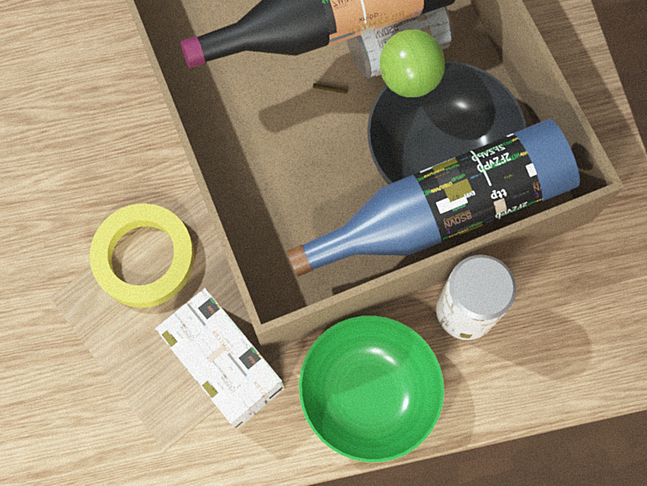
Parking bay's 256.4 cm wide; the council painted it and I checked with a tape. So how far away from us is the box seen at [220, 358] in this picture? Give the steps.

Physical span ≈ 6.6 cm
Edge pixels: (195, 379), (245, 337)
Span in the image = √((245 − 195)² + (379 − 337)²) = 65 px
Focal length ≈ 950 px
Depth = focal length × physical span / span in the image = 950 × 6.6 / 65 = 96.5 cm
